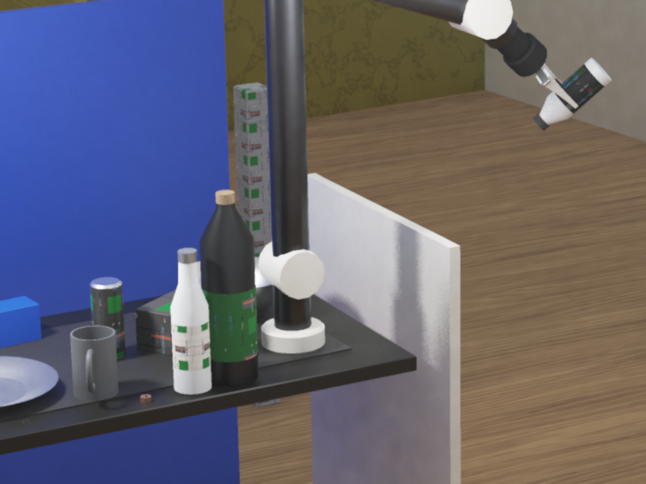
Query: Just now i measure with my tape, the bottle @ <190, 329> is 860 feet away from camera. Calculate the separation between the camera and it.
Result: Roughly 11.3 feet. The 860 feet figure must have the wrong number or unit.
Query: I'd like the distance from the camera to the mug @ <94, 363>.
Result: 11.3 feet
